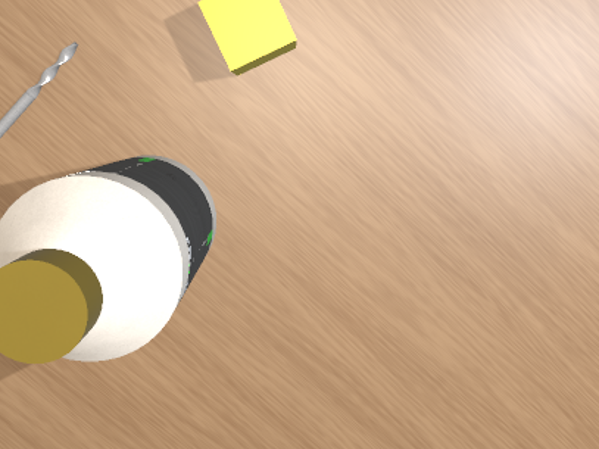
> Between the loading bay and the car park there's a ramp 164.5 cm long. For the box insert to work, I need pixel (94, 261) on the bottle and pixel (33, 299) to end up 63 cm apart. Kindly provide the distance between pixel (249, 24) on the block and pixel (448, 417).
23.4 cm
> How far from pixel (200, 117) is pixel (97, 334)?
13.4 cm
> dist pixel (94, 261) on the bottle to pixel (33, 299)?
2.2 cm
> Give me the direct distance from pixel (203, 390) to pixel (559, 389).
19.7 cm
